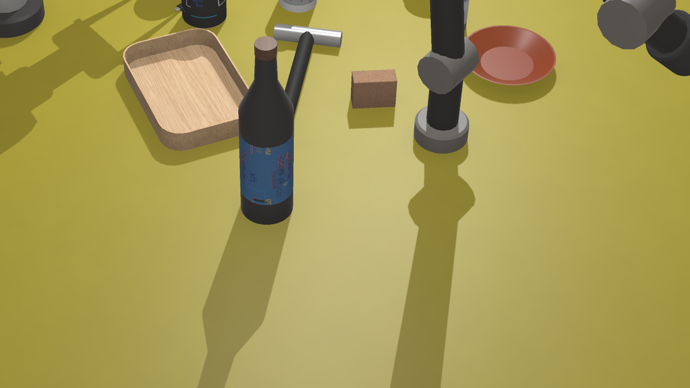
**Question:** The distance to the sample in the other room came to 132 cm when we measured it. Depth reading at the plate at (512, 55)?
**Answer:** 232 cm

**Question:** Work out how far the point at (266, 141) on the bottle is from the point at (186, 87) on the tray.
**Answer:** 36 cm

